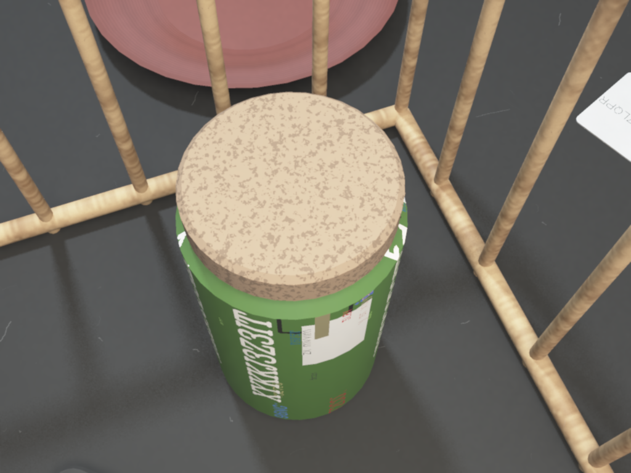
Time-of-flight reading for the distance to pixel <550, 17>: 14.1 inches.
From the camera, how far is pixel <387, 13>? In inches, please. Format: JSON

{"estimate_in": 13.3}

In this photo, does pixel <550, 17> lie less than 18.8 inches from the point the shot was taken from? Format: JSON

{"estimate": true}

